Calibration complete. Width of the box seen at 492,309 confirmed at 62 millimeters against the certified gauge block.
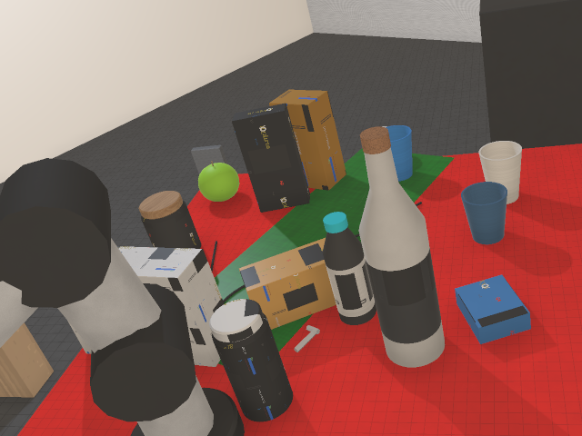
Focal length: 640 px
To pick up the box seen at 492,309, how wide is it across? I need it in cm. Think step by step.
True size = 6.2 cm (as stated)
There's nothing to calculate: the width is 6.2 cm.
